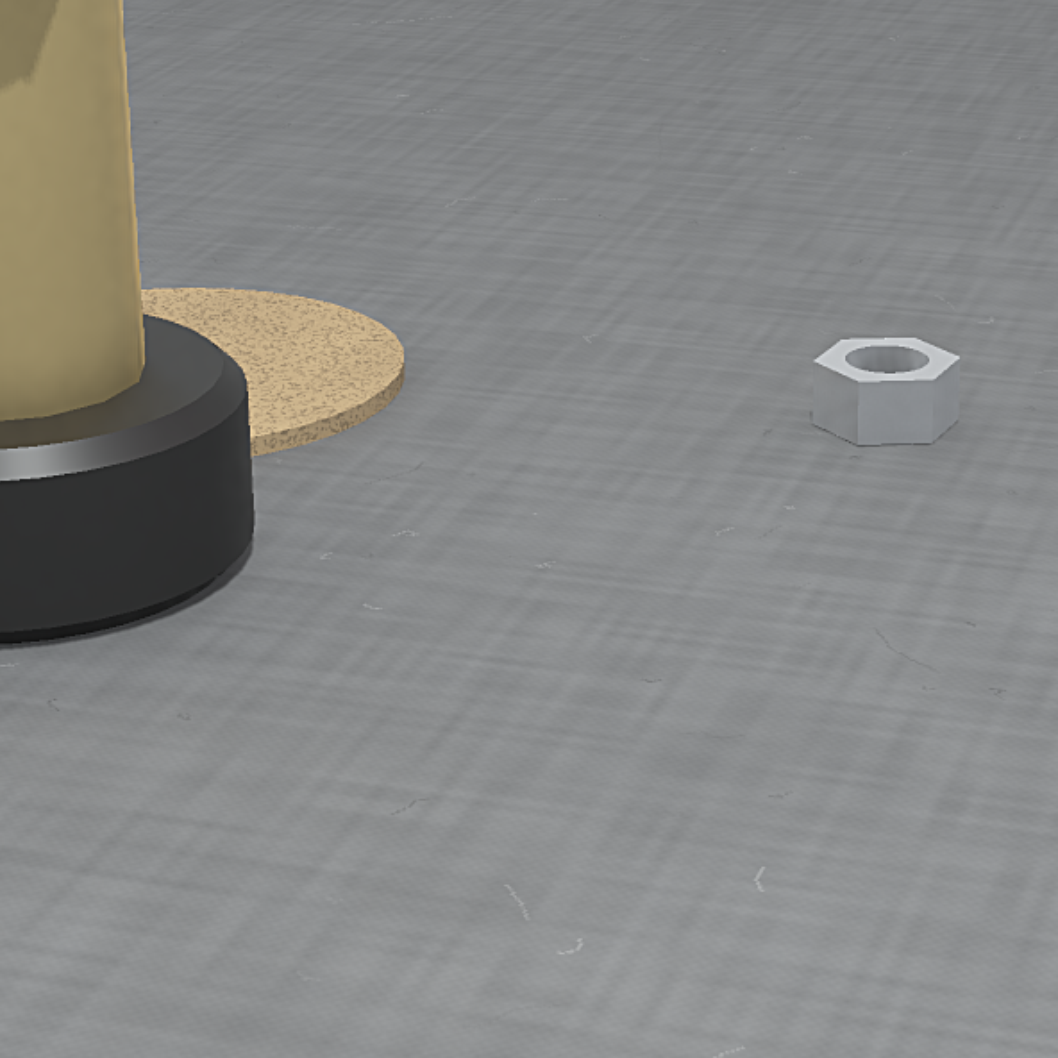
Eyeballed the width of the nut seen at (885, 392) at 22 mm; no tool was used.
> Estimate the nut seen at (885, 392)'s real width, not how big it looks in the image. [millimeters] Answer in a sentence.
The width across the nut seen at (885, 392) works out to 29 mm.
